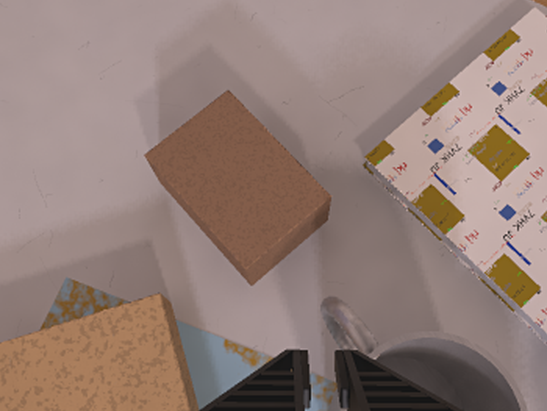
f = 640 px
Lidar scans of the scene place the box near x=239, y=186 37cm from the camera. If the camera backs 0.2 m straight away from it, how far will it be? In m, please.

0.57

